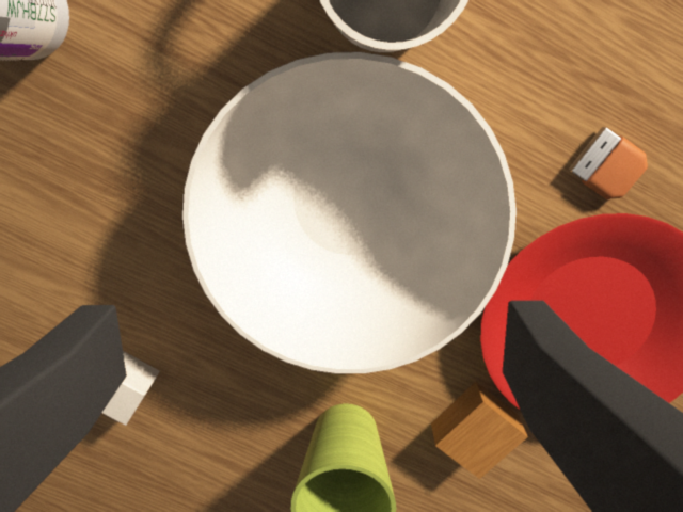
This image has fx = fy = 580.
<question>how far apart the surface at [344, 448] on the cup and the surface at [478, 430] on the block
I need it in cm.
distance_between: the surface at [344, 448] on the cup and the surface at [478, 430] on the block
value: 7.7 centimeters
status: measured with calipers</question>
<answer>Taking depth into account, the surface at [344, 448] on the cup and the surface at [478, 430] on the block are 7.7 cm apart.</answer>
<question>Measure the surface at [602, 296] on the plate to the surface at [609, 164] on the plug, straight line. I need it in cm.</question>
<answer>Measured point to point, the surface at [602, 296] on the plate and the surface at [609, 164] on the plug are 7.1 cm apart.</answer>
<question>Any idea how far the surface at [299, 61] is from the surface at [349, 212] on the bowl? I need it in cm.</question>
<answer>A string stretched from the surface at [349, 212] on the bowl to the surface at [299, 61] would measure 8.9 cm.</answer>
